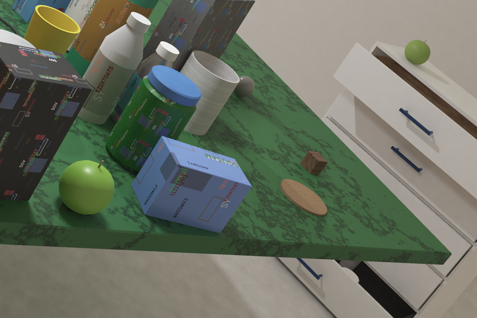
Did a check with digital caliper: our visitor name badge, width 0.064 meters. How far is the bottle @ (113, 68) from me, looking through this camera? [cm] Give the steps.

Actual size: about 5.6 cm
Endpoints: (94, 56), (131, 77)
Apparent size = sqrt((131 - 94)^2 + (77 - 56)^2) = 43 px
Focal length: about 860 px
Depth = focal length * actual size / apparent size = 860 * 5.6 / 43 = 112.0 cm
